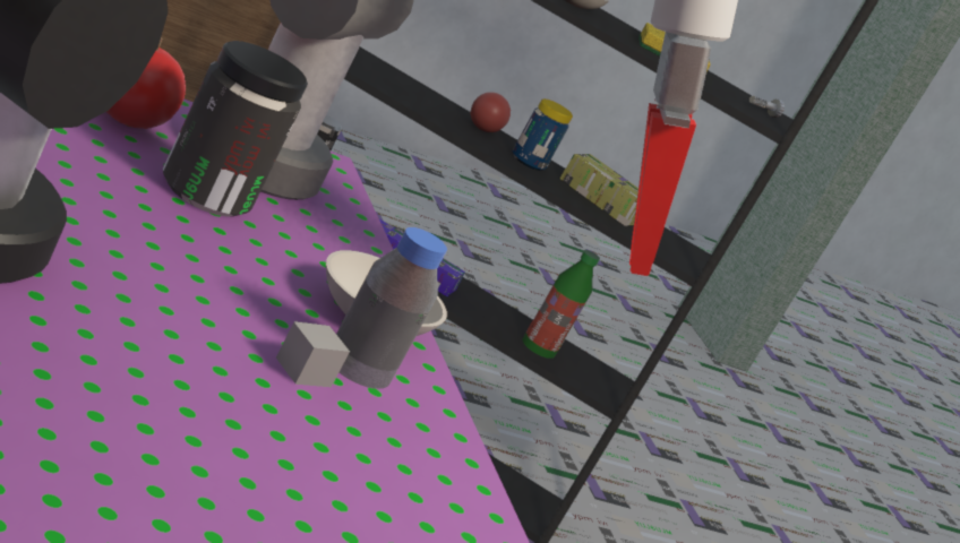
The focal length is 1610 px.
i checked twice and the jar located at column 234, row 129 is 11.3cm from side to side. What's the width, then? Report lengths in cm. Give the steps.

True size = 11.3 cm (given)
Answer: 11.3 cm
